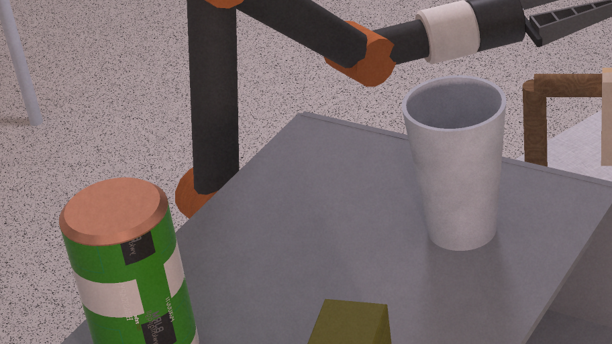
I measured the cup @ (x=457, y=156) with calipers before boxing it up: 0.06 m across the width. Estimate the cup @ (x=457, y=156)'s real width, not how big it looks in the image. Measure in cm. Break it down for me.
Real size = 6.0 cm (your figure)
No estimate is needed, so the answer is 6.0 cm.
